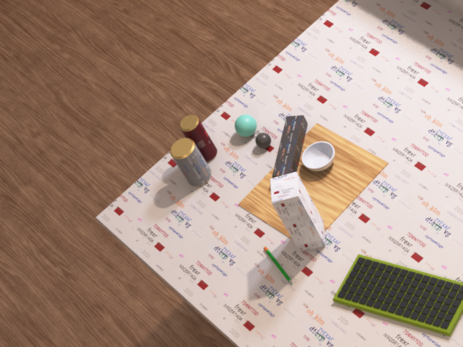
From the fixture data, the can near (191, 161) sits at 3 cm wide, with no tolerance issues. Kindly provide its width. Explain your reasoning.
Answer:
Real size ≈ 3.0 cm, as given
No estimate is needed, so the answer is 3.0 cm.
